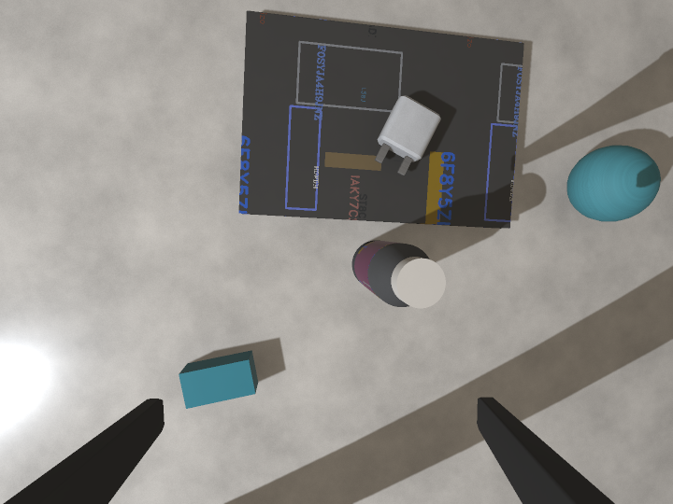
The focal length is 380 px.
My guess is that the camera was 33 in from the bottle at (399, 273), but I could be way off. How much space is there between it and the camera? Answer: Depth: 8.7 in.
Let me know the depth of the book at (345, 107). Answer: It's roughly 12.7 in from the lens.
